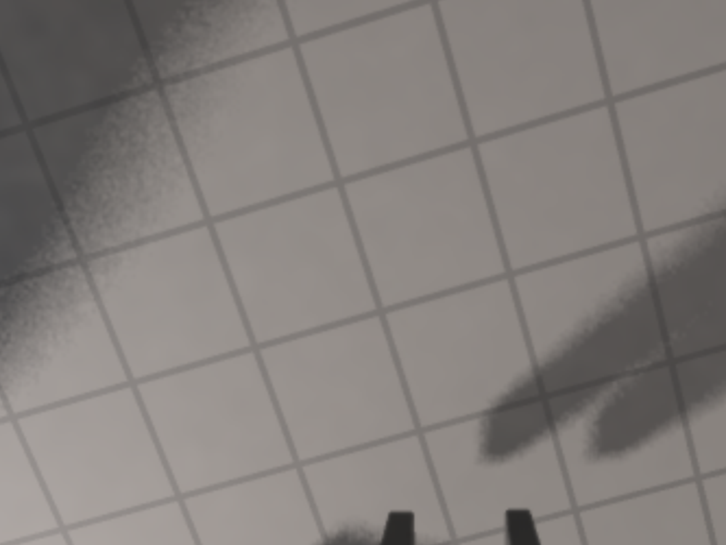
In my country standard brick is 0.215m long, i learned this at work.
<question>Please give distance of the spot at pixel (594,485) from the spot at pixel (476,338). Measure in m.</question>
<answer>0.028m</answer>
